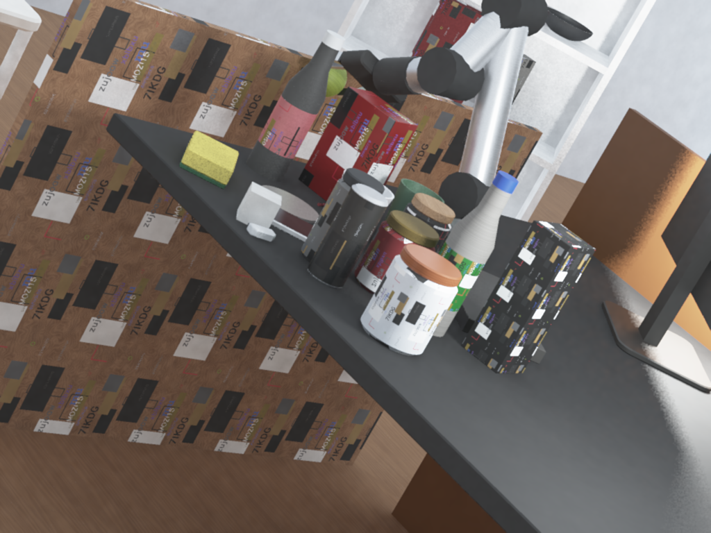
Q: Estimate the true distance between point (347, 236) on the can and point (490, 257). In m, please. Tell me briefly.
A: roughly 0.62 metres
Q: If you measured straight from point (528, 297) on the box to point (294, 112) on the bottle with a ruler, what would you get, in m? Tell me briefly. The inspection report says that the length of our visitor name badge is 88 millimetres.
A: Around 0.5 metres, point to point.
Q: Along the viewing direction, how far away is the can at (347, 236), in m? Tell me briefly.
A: Approximately 2.48 metres.
